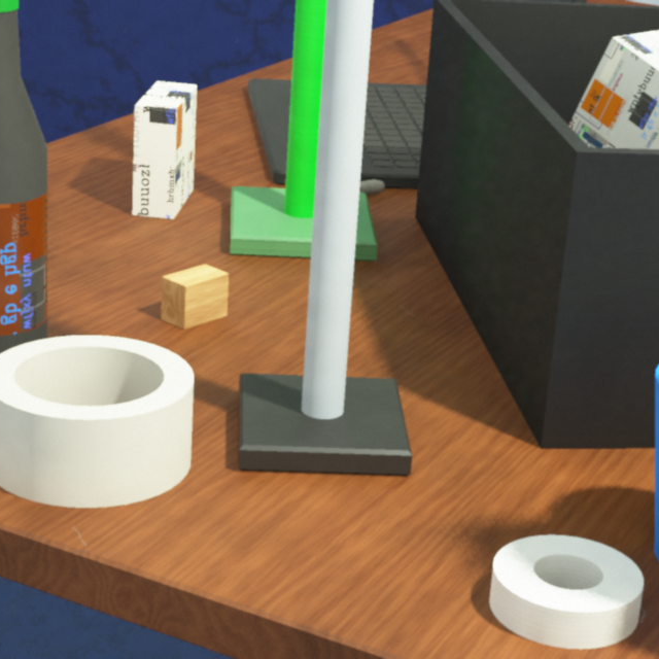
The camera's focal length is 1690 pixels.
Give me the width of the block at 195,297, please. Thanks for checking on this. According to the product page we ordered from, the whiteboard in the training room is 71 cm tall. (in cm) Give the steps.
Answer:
Depth ≈ 106.5 cm
Edges: (162, 296), (227, 297)
Size in pixels = √((227 − 162)² + (297 − 296)²) = 65 px
Physical size = depth × size in pixels / focal length = 106.5 × 65 / 1690 = 4.1 cm
